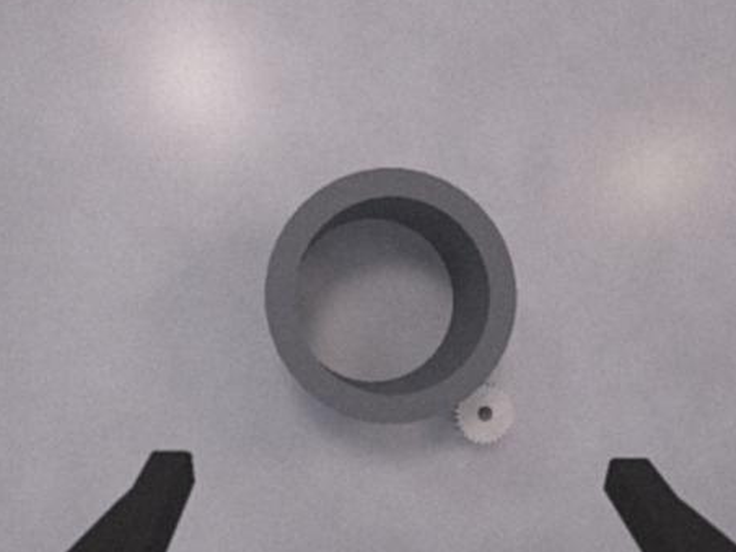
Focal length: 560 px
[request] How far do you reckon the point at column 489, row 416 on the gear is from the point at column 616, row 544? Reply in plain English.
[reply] About 98 mm apart.
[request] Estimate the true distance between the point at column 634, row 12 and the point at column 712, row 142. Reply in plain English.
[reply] Just about 77 mm.
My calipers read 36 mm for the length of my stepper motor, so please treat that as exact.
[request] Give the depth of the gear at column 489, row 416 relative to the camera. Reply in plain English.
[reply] I'd estimate 252 mm.
